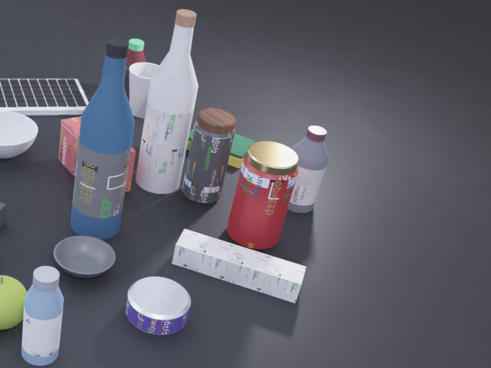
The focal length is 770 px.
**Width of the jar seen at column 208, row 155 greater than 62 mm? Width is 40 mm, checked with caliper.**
Nope.

